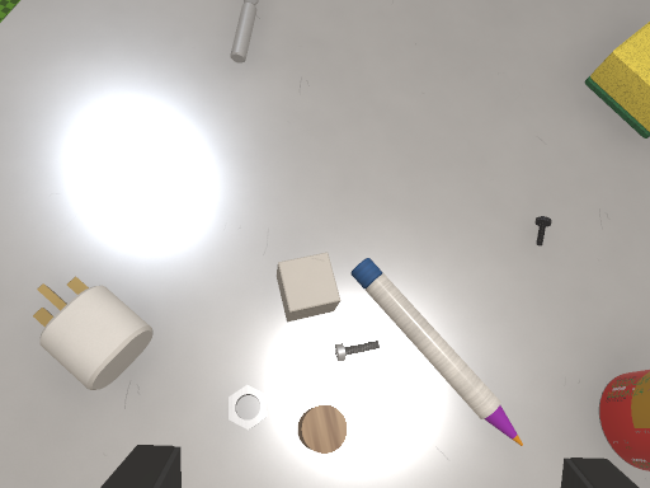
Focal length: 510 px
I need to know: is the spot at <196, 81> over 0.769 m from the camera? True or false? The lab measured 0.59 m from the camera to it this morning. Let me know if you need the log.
False.
